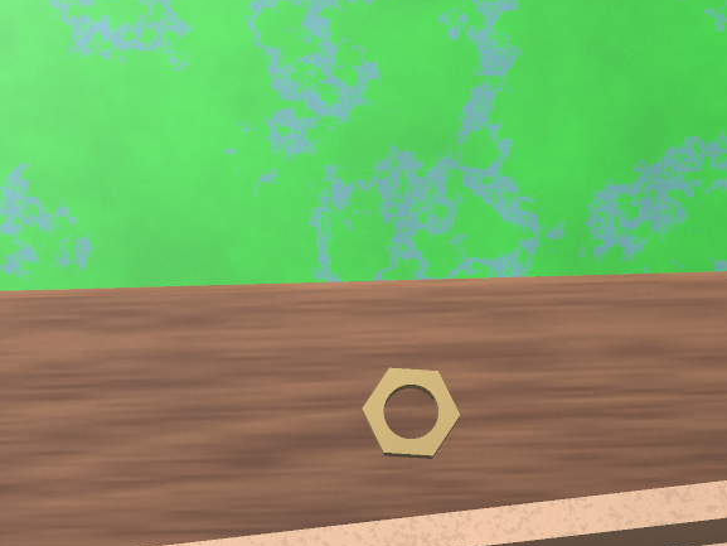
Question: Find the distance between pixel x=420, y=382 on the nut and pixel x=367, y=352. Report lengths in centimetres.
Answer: The straight-line distance between pixel x=420, y=382 on the nut and pixel x=367, y=352 is 1.8 centimetres.

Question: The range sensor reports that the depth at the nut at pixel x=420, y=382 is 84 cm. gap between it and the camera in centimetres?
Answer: Seen from the camera, the nut at pixel x=420, y=382 lies at a depth of 84 centimetres.

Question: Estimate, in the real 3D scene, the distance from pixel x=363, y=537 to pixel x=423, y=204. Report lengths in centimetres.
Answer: From pixel x=363, y=537 to pixel x=423, y=204 it is 80.7 centimetres.

